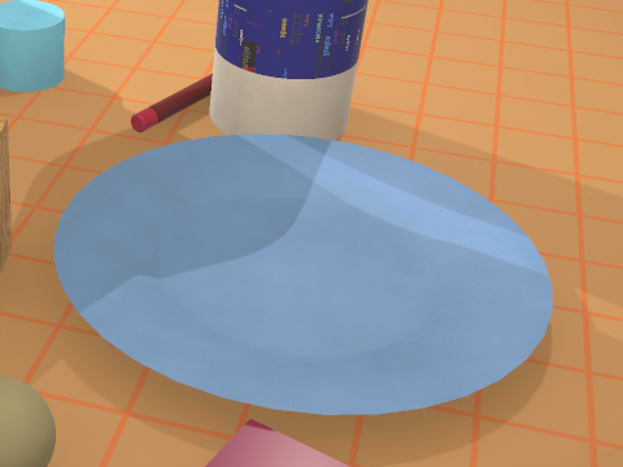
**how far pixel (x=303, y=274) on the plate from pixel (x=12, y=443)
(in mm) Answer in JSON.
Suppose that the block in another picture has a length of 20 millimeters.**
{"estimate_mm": 181}

